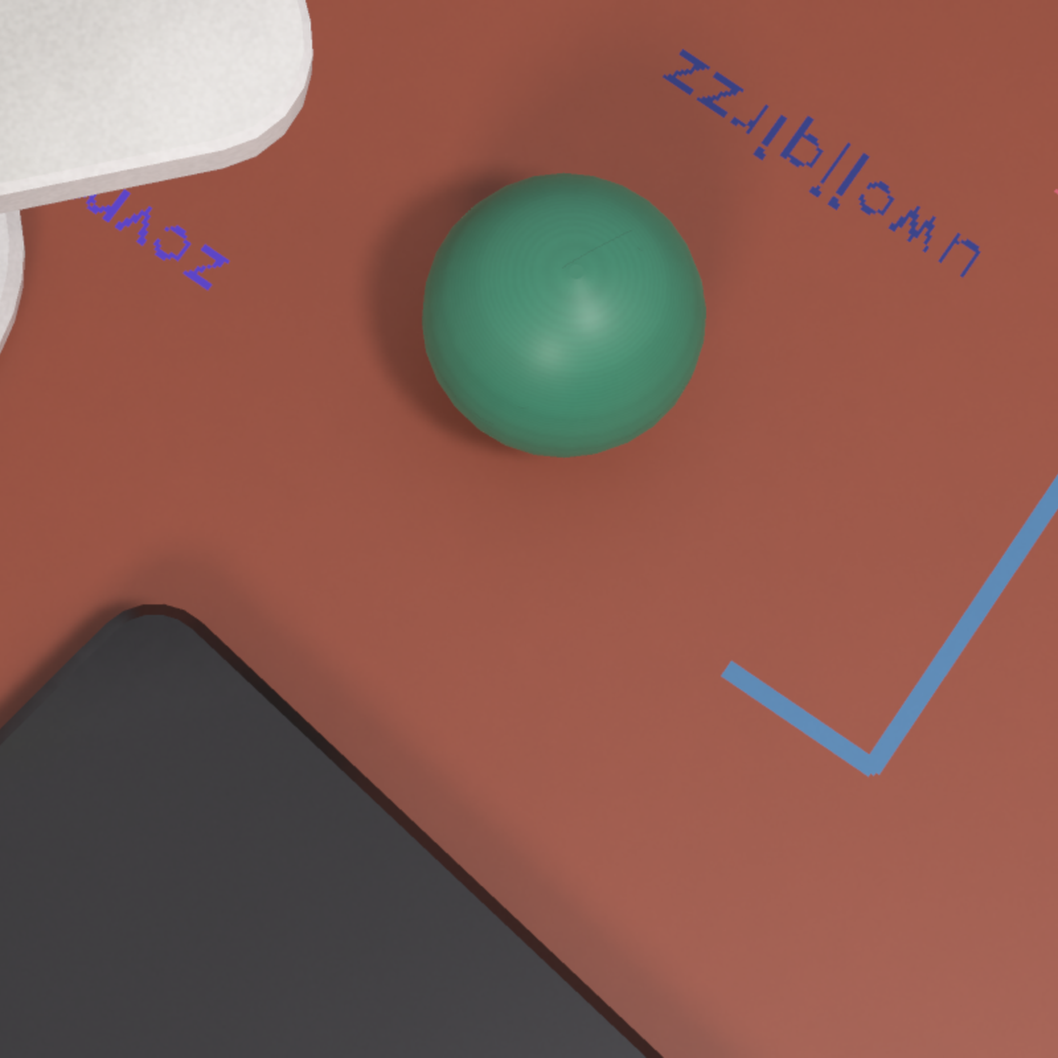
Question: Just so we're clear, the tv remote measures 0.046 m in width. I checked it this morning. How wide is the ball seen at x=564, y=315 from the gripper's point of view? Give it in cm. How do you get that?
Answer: Distance ~ 55.0 cm
Opposite edges: (464, 415), (663, 216)
Apparent span = sqrt((663 - 464)**2 + (415 - 216)**2) = 281 px
Focal length ~ 3980 px
True span = distance * apparent span / focal length = 55.0 * 281 / 3980 = 3.9 cm
